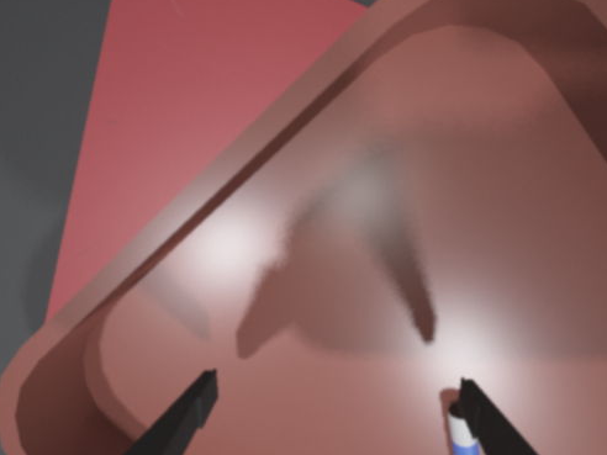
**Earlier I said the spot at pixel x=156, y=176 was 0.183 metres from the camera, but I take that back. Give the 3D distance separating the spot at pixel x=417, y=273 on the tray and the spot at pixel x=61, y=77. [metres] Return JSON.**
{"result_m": 0.15}

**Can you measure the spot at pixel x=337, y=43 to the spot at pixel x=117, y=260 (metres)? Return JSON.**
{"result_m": 0.086}

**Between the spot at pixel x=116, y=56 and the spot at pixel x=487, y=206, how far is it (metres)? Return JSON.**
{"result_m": 0.142}

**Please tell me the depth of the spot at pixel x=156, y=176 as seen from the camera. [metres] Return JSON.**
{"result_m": 0.137}

